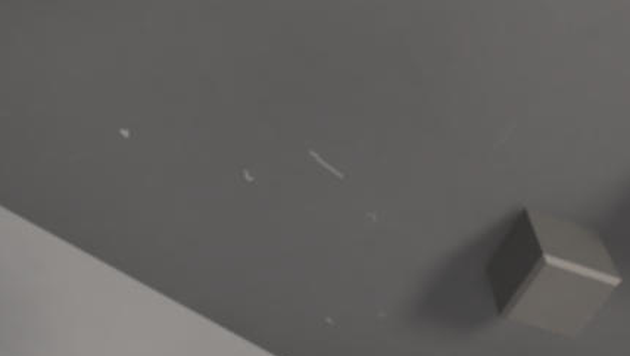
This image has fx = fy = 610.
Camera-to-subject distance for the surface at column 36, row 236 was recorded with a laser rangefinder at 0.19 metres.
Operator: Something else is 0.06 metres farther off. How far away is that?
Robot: 0.25 metres.
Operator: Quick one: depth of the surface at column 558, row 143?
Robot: About 0.165 metres.
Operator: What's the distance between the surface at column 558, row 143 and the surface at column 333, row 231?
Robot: About 0.071 metres.
